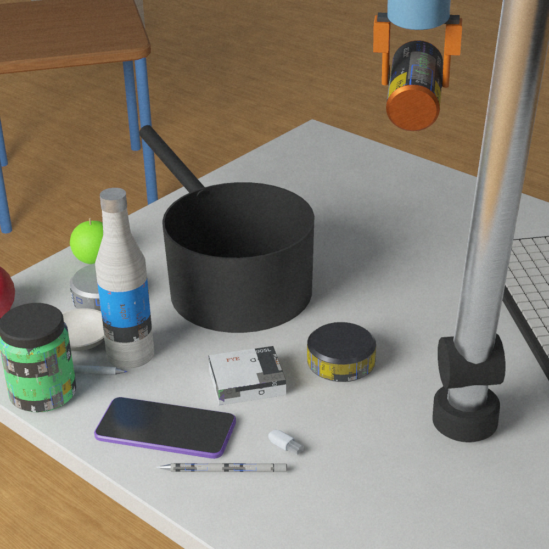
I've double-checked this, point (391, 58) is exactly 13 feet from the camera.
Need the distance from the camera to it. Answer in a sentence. It's 13 feet away.
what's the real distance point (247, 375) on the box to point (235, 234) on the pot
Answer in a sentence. It comes to 1.1 feet.
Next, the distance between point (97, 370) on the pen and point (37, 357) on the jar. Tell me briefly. Straight line: 0.4 feet.
